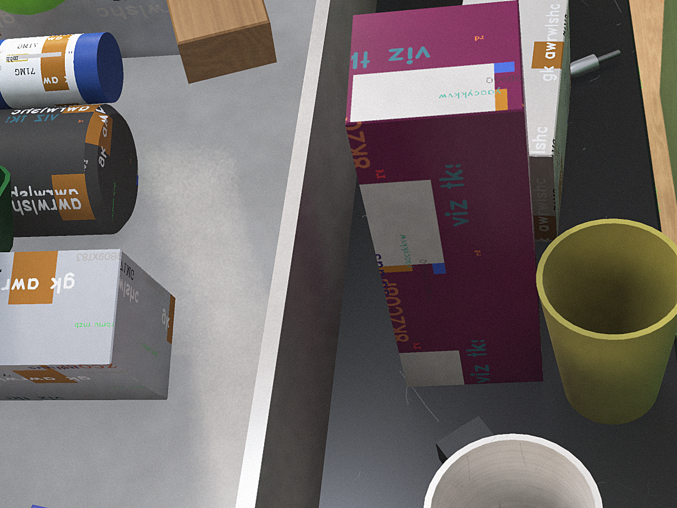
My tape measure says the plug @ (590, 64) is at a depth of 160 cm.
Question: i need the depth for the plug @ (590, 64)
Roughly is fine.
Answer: 160 cm

